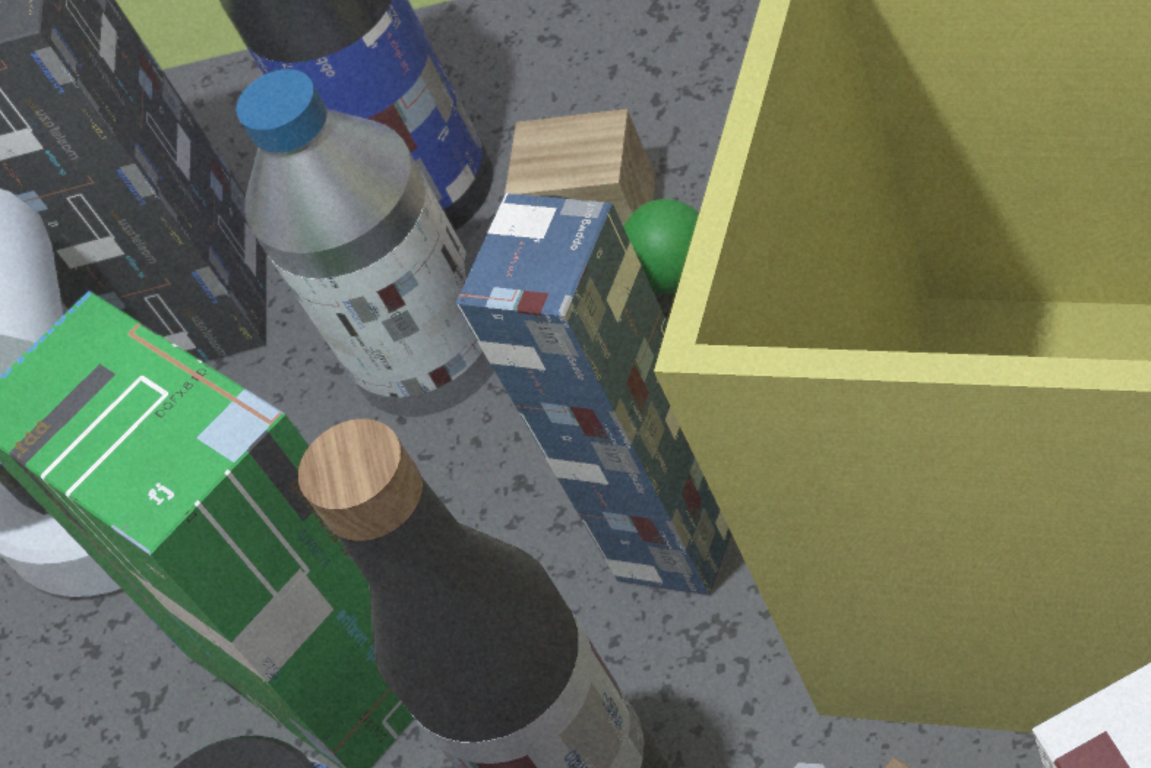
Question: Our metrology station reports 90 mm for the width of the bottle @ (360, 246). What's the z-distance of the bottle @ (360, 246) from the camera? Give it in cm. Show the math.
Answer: Actual span ≈ 9.0 cm (as stated)
Opposite edges: (290, 286), (431, 192)
Span in pixels = √((431 - 290)² + (286 - 192)²) = 169 px
Focal length ≈ 2140 px
Depth = focal length × actual span / span in pixels = 2140 × 9.0 / 169 = 114.0 cm
